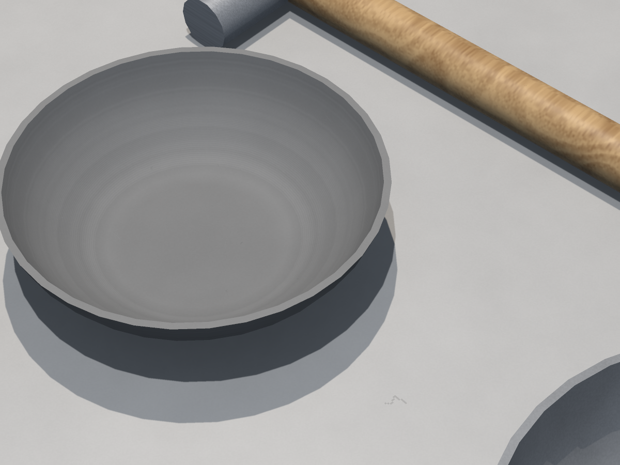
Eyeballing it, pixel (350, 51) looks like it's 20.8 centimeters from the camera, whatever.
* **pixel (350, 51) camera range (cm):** 69.2
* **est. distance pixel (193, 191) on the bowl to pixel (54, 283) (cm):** 8.6
